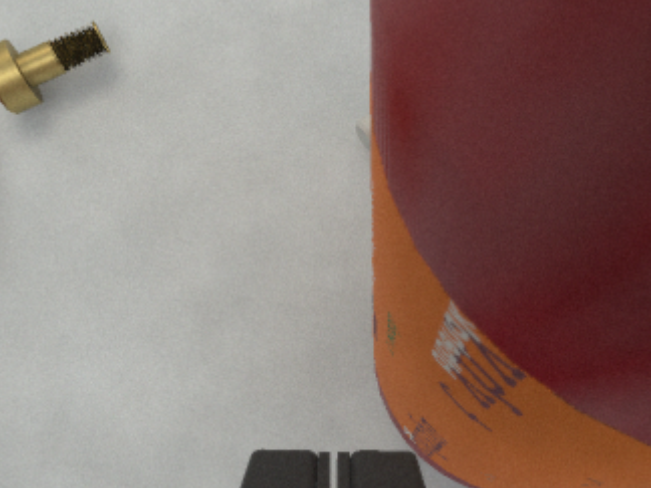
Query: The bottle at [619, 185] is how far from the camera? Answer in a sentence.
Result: Relative to the camera, the bottle at [619, 185] sits at a depth of 33 millimetres.
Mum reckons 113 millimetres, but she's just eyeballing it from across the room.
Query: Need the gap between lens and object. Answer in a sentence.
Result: The range from the camera to the bottle at [619, 185] is 33 millimetres.
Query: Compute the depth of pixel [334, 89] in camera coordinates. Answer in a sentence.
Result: Pixel [334, 89] sits 206 millimetres from the camera.
